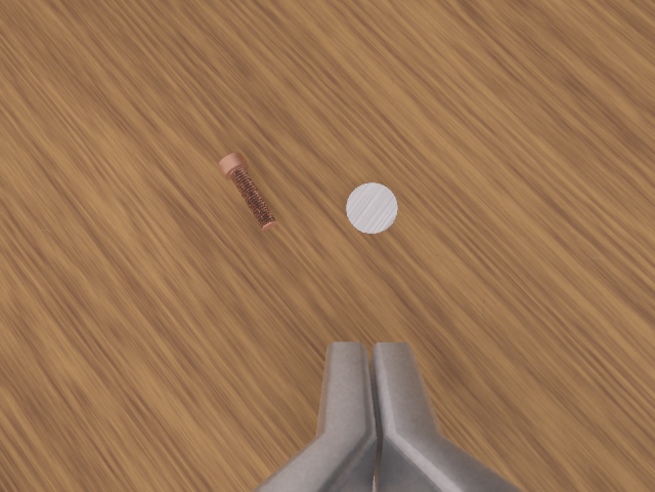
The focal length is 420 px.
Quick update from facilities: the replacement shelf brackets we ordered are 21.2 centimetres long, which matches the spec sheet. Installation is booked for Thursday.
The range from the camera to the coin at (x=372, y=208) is 19.3 centimetres.
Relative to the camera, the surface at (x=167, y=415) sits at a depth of 19.6 centimetres.
